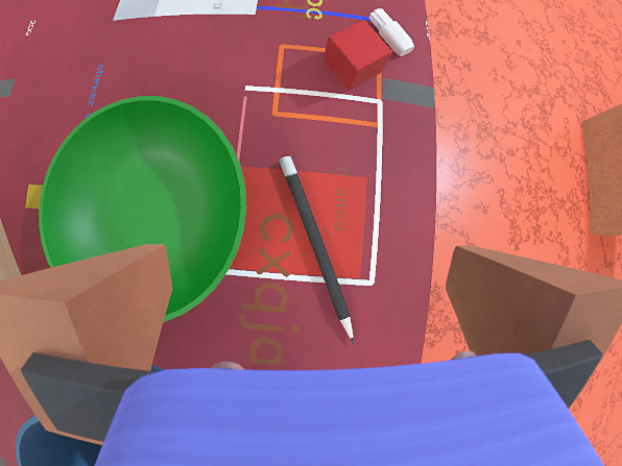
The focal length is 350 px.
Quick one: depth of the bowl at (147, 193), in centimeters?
20.7
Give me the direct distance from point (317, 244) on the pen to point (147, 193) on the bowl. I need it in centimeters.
11.5
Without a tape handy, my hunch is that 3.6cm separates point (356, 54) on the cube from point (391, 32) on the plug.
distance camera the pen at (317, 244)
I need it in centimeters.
21.1
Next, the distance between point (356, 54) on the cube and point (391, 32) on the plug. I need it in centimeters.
5.2
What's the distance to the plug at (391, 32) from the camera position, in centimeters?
21.9
